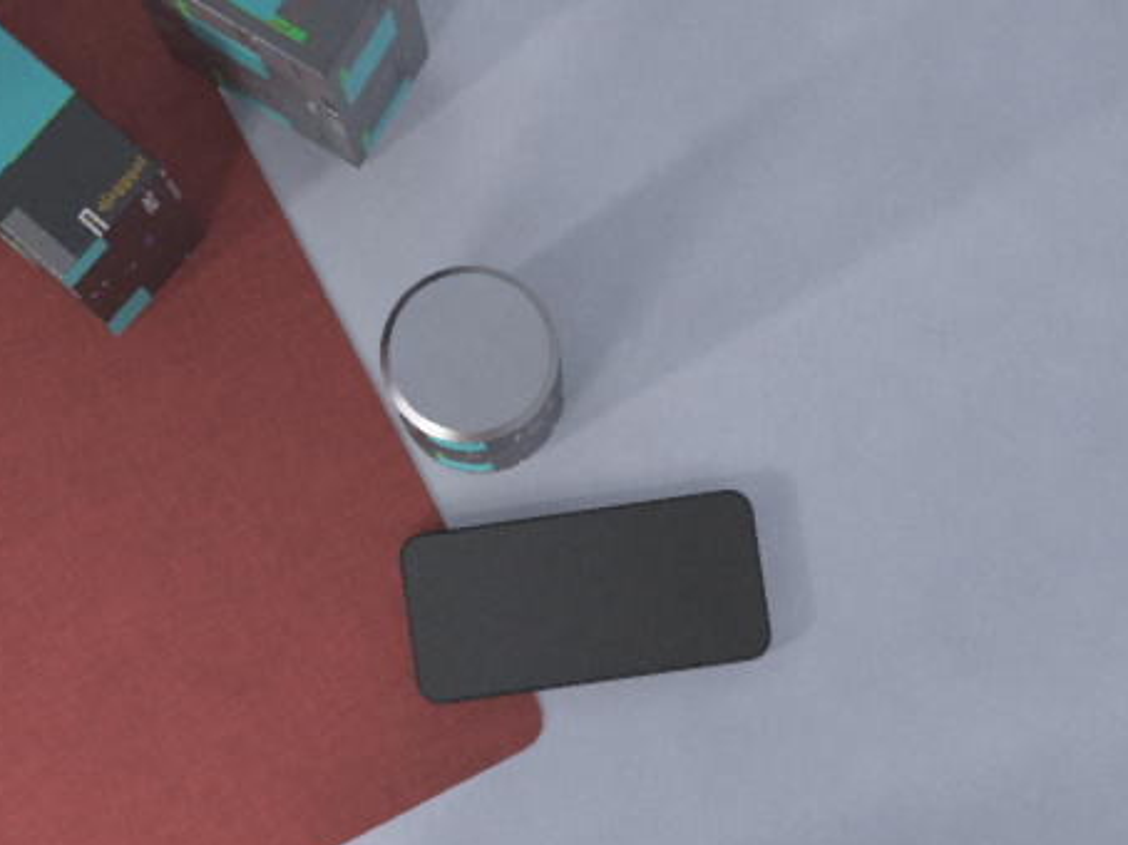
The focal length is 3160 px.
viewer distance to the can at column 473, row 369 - 1.3 m
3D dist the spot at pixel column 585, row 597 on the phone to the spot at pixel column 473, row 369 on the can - 0.14 m
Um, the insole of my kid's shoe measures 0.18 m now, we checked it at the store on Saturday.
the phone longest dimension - 0.16 m
